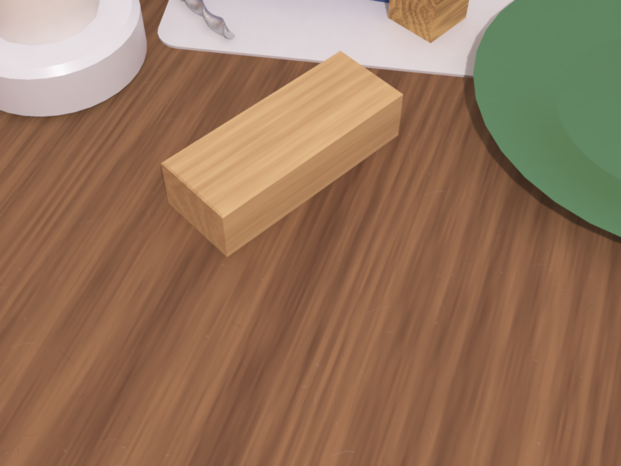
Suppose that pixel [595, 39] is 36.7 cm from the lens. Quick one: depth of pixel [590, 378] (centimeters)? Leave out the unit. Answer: 27.3
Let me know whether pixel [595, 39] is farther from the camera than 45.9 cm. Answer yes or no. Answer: no
